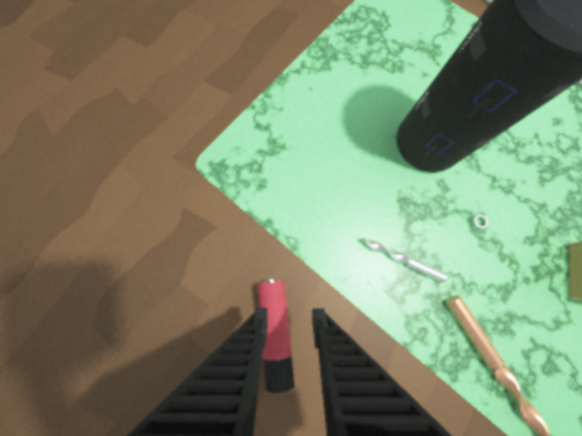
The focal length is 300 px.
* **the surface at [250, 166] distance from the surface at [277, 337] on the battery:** 13 centimeters.
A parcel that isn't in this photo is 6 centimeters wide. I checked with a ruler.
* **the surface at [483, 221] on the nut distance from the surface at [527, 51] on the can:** 14 centimeters.
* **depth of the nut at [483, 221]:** 23 centimeters.
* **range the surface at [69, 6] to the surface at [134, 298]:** 27 centimeters.
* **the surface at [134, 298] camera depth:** 21 centimeters.
